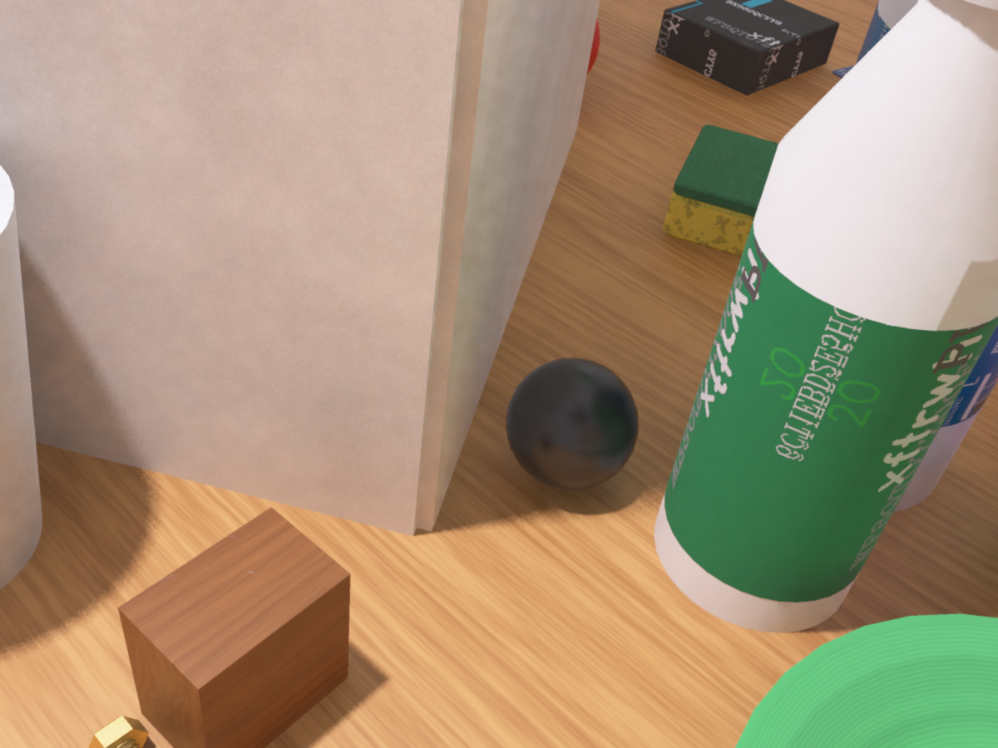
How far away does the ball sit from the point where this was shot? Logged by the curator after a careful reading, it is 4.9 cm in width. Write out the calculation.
True size ≈ 4.9 cm (given)
Endpoints: (506, 423), (638, 423)
Size in pixels = 638 - 506 = 132 px
Focal length ≈ 1000 px
Distance from the camera = focal length · true size / size in pixels = 1000 · 4.9 / 132 = 37.1 cm
